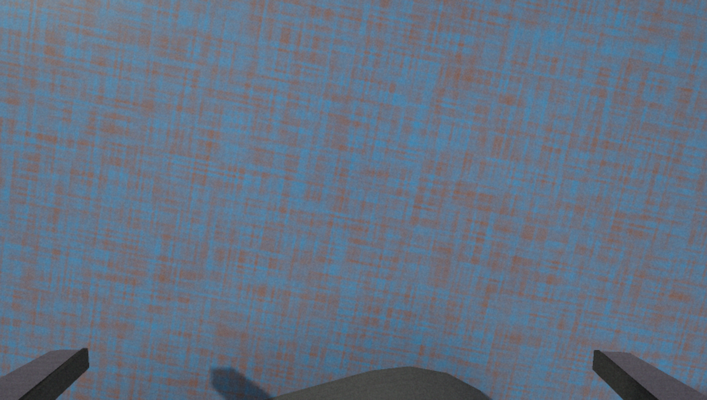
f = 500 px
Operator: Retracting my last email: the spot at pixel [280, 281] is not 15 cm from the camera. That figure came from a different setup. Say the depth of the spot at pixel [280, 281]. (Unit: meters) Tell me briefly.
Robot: Looks like 0.129 metres.
